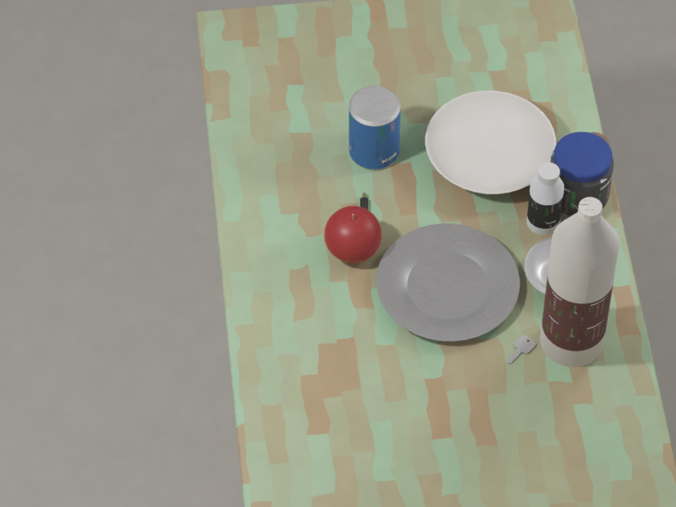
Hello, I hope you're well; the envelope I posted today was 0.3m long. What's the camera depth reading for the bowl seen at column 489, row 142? Roughly 3.43m.
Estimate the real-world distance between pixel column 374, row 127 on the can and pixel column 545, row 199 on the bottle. Roughly 0.27m.
